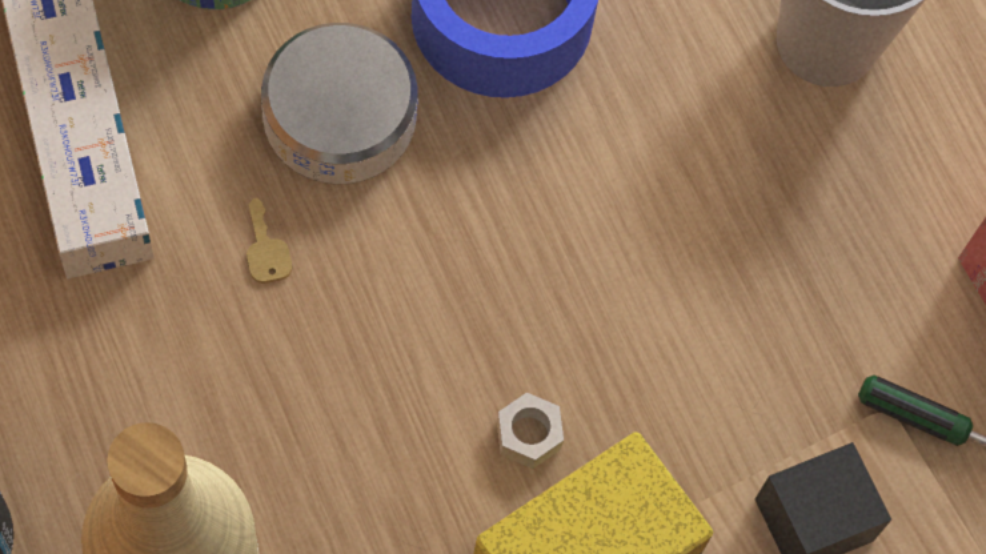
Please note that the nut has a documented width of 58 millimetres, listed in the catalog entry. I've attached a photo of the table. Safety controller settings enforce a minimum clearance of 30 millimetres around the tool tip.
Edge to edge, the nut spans 58 millimetres.
